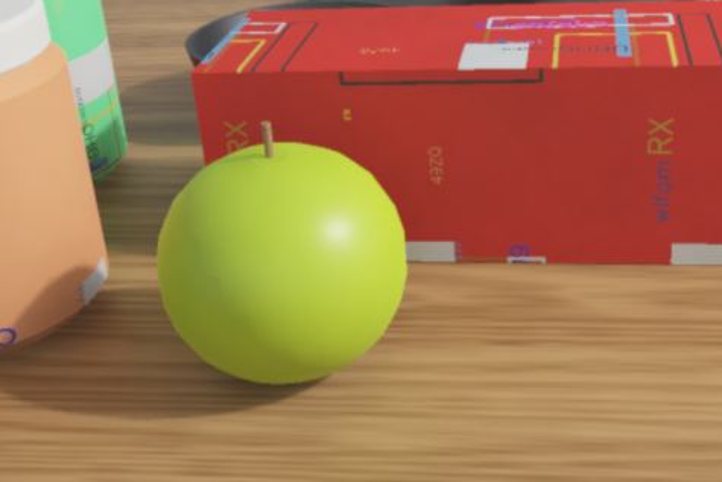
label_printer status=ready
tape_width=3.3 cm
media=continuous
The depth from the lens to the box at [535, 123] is 35.3 cm.
